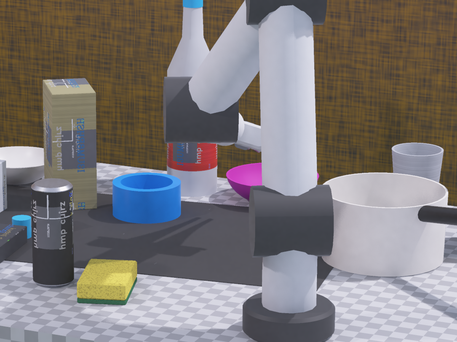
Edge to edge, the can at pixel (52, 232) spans 0.05 meters.
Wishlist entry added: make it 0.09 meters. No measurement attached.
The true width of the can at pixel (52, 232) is 0.05 meters.
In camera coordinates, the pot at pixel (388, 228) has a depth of 2.4 meters.
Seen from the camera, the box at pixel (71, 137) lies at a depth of 2.67 meters.
